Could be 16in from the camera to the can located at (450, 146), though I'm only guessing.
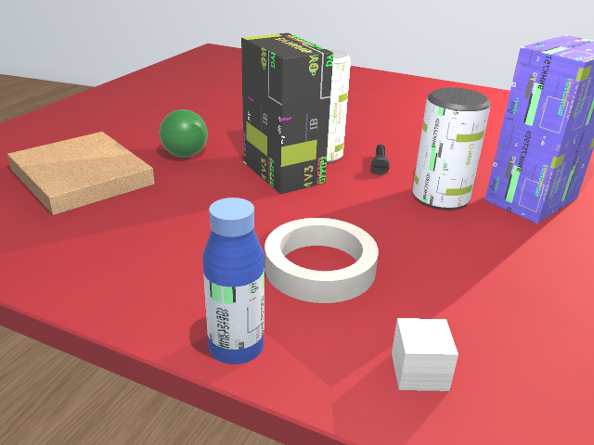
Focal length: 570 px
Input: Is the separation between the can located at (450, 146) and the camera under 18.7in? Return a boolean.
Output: False
